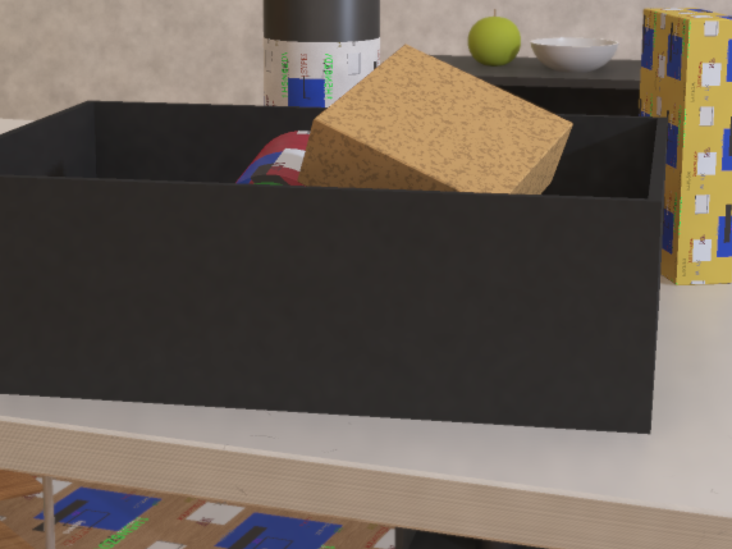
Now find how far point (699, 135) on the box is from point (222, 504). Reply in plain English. The vector from point (699, 135) on the box to point (222, 504) has a length of 2.177 meters.
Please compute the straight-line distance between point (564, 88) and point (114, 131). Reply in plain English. The 3D distance between point (564, 88) and point (114, 131) comes to 1.422 meters.
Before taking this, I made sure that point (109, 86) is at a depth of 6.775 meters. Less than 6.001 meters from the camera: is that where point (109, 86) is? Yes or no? no
